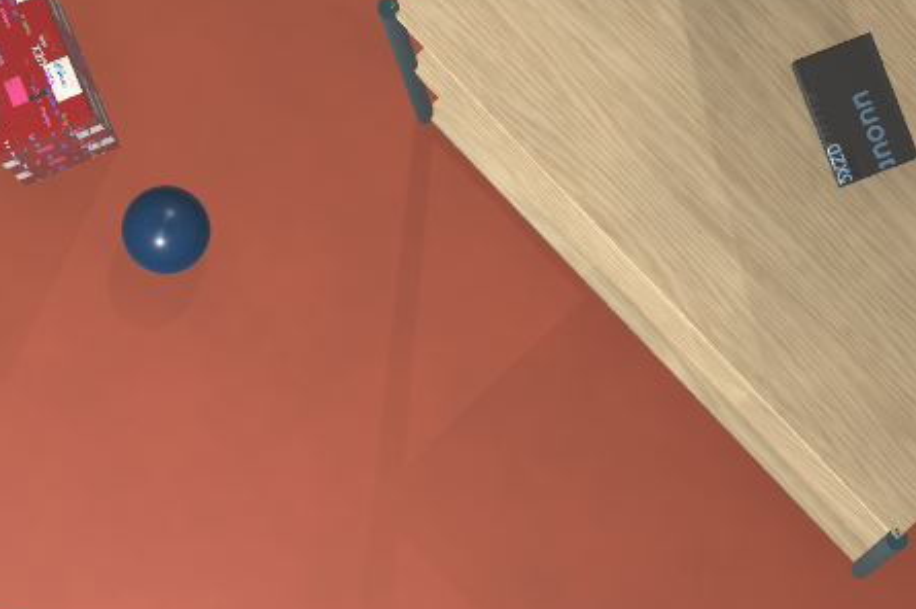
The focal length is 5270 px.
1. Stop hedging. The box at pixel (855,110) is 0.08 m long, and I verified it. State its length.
0.08 m
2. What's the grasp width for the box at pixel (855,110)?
0.05 m
